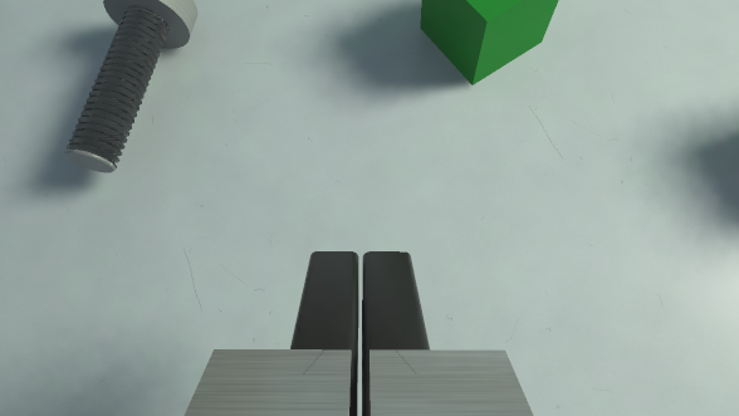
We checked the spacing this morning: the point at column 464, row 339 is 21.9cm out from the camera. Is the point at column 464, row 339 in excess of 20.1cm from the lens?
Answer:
yes
